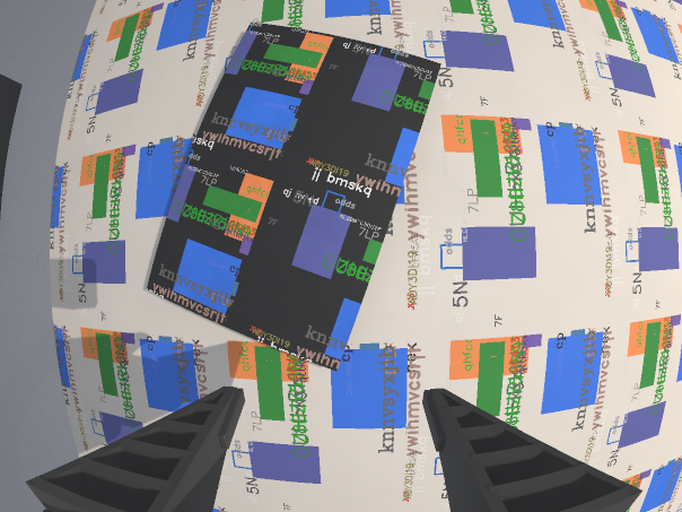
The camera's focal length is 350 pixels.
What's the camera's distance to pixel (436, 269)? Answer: 221mm
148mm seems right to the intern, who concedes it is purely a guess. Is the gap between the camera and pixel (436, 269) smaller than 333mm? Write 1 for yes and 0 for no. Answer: 1
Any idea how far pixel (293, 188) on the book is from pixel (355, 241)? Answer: 52mm
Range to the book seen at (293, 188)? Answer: 218mm
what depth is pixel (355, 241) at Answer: 213mm
